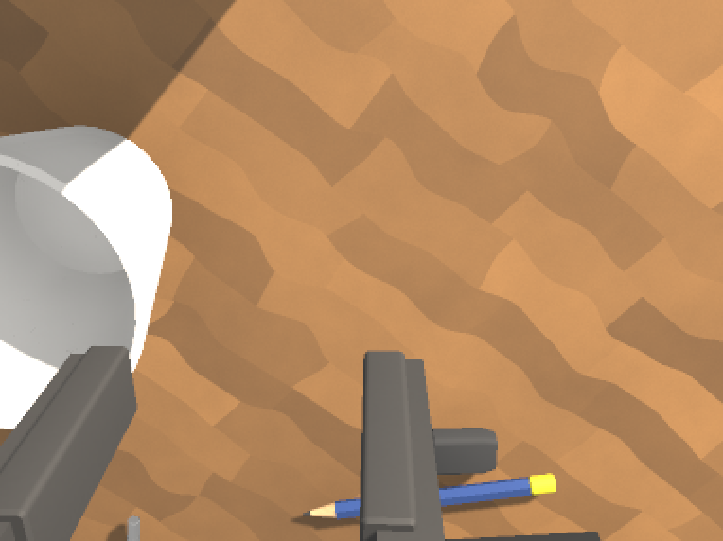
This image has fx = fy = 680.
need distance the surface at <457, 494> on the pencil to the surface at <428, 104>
around 0.179 meters
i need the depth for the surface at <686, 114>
around 0.248 meters
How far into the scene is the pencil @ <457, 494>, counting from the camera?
around 0.316 meters
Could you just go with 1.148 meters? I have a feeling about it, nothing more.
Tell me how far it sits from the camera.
around 0.316 meters
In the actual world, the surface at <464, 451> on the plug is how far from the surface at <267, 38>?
around 0.191 meters
